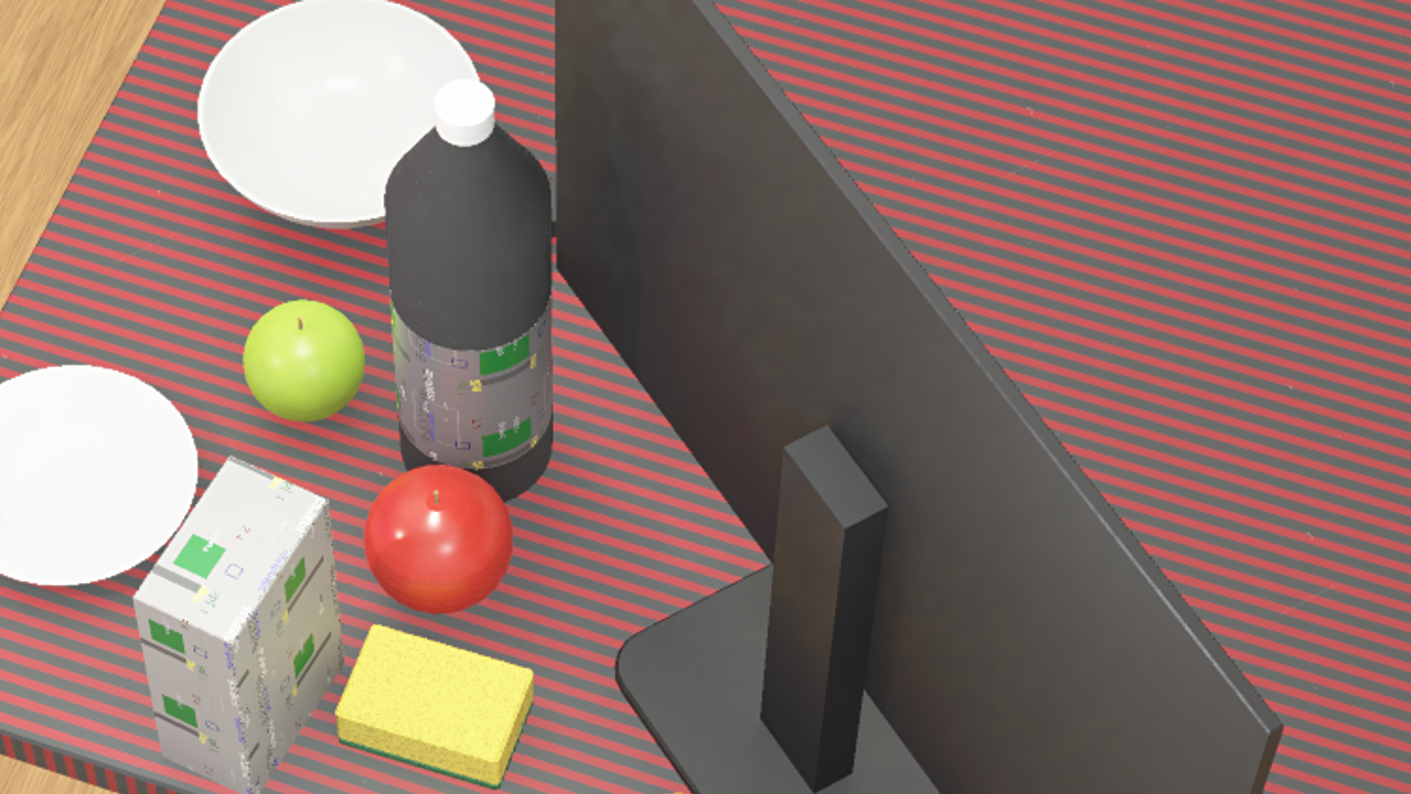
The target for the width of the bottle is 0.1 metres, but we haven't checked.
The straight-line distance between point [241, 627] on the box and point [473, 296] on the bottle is 0.22 metres.
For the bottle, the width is 0.09 metres.
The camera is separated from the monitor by 1.93 metres.
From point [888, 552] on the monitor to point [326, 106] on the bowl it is 0.6 metres.
